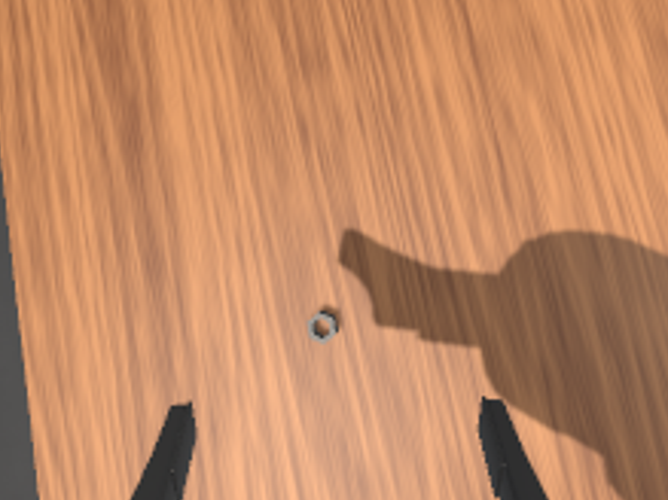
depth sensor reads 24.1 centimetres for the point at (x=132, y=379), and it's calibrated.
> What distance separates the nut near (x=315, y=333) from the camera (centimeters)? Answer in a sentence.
It's 21.9 centimeters away.
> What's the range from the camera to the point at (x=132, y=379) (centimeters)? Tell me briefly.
Using the given value, 24.1 centimeters.
